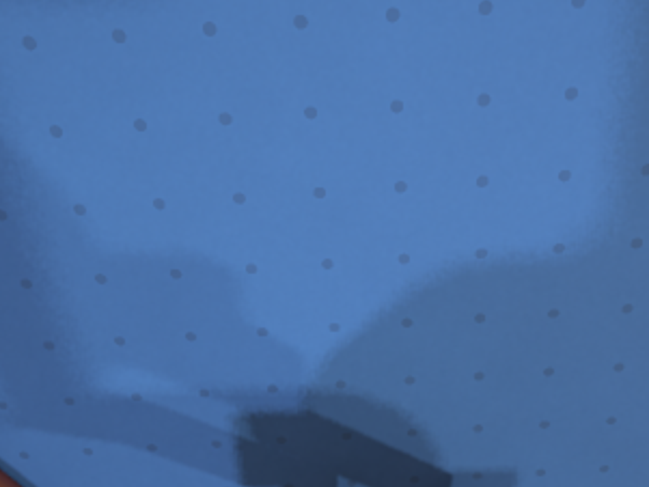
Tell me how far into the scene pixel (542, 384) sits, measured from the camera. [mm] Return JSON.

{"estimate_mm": 120}

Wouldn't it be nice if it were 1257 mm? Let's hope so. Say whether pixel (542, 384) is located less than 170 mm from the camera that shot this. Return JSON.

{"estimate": true}

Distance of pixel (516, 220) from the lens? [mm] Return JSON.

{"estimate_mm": 106}

